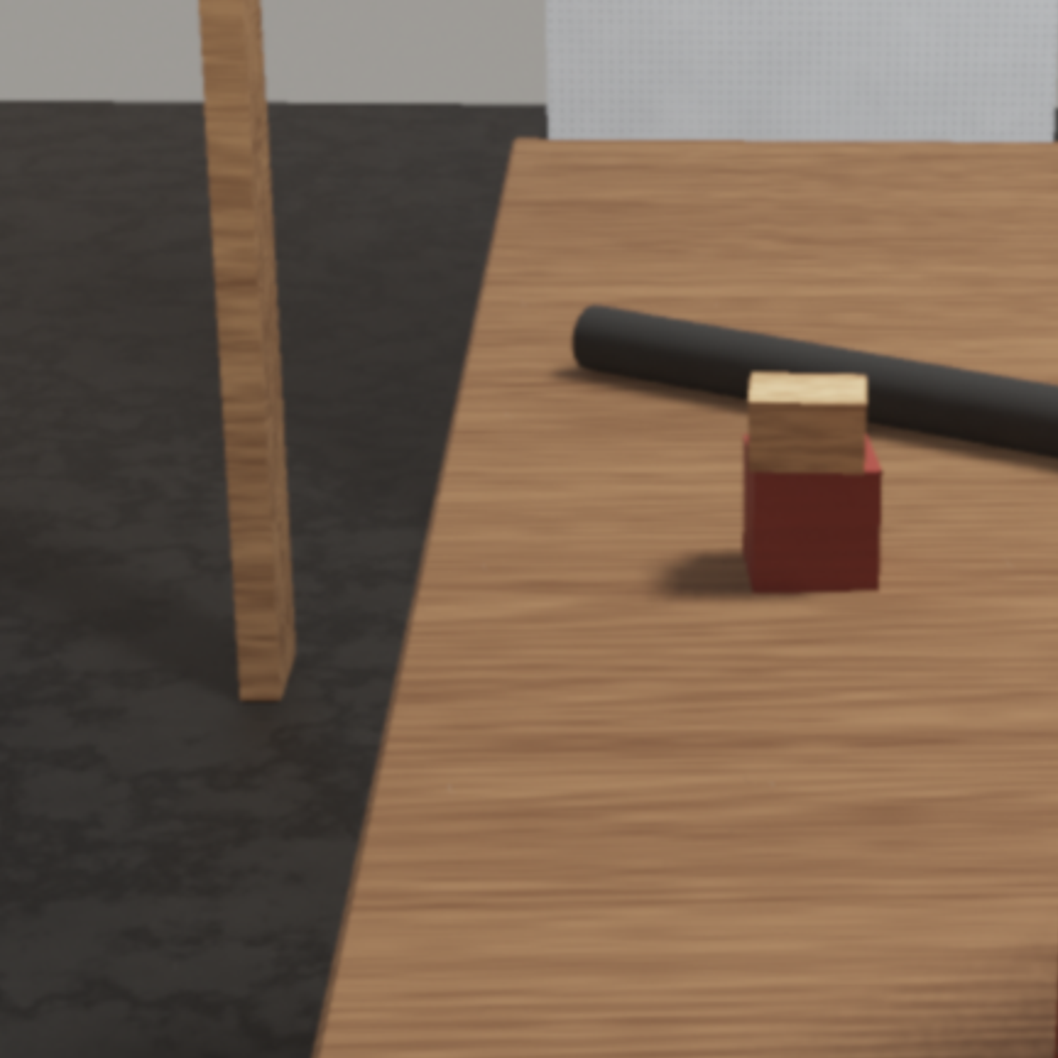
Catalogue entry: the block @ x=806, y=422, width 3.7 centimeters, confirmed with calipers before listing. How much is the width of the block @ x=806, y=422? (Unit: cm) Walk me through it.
True size ≈ 3.7 cm (your figure)
So the width is 3.7 cm.
